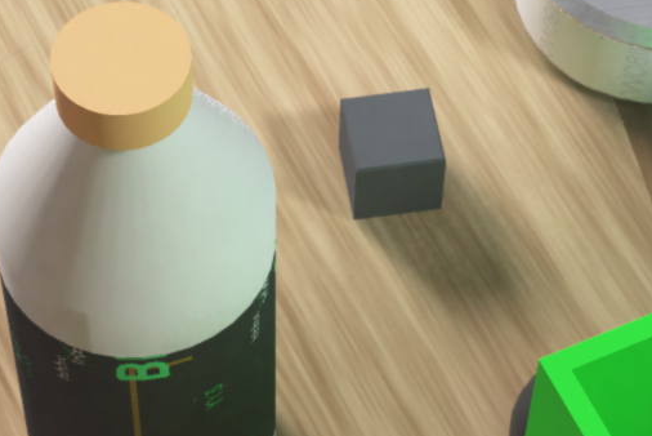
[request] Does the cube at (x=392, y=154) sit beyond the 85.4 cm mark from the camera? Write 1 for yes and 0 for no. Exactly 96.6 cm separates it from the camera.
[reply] 1
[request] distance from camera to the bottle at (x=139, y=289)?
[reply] The depth is 76.4 cm.
